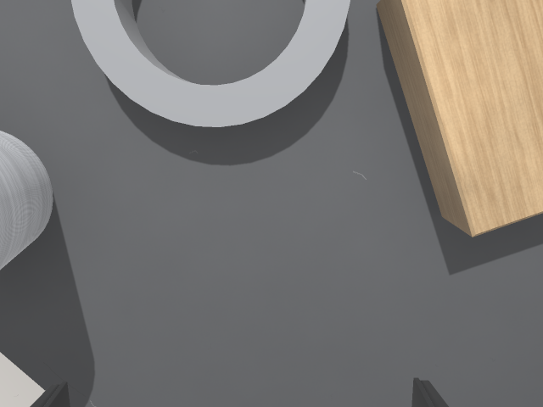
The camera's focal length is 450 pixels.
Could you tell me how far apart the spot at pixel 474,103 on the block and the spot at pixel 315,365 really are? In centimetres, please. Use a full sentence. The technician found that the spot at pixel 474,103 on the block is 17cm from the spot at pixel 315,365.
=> The direct distance between the spot at pixel 474,103 on the block and the spot at pixel 315,365 works out to 17cm.
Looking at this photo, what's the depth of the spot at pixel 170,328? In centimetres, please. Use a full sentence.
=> Along the camera's viewing axis, the spot at pixel 170,328 is 26cm out.
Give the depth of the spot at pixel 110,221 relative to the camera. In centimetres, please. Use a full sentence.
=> Relative to the camera, the spot at pixel 110,221 sits at a depth of 25cm.
